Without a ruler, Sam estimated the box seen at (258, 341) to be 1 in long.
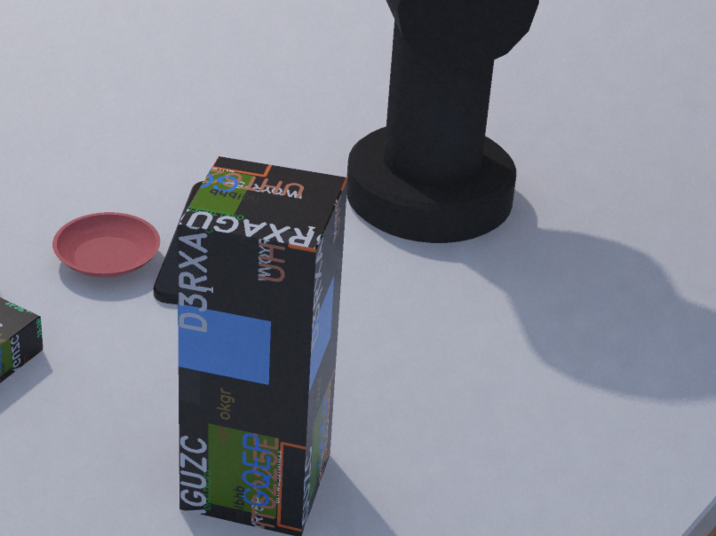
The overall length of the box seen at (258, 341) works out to 8.2 in.
